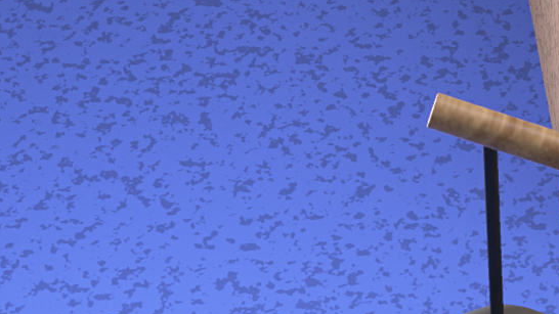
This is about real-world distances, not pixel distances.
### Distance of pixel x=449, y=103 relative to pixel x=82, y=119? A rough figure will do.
About 58 cm

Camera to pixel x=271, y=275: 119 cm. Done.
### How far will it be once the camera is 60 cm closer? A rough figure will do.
59 cm

